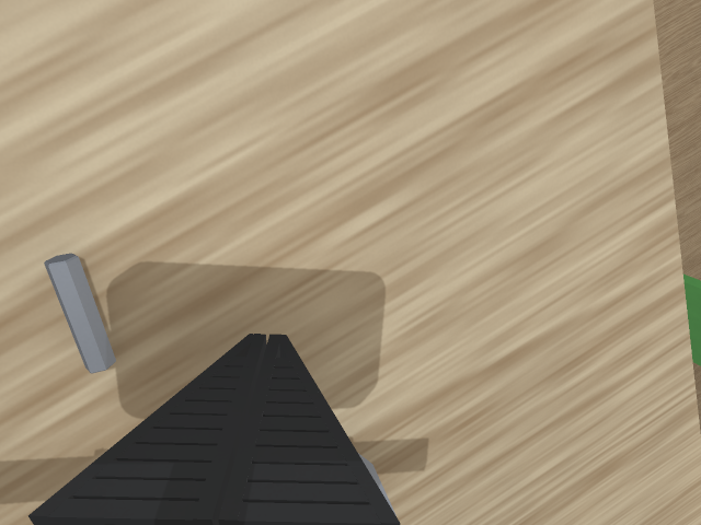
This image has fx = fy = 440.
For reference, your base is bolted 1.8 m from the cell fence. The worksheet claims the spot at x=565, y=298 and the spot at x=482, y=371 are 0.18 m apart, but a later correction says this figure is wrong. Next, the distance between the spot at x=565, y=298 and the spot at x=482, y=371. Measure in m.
0.043 m

